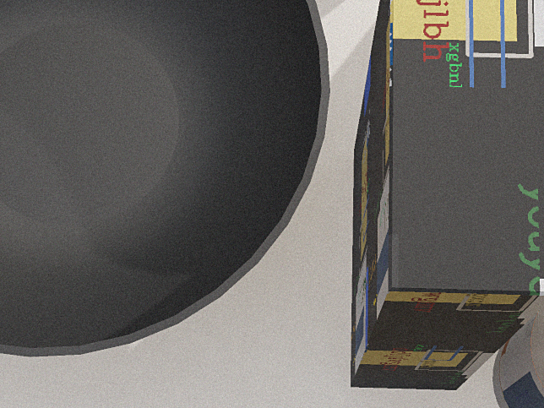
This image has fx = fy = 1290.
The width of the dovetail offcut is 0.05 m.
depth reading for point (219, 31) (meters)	0.49
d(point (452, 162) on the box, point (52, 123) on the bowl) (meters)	0.22
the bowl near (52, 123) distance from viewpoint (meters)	0.49
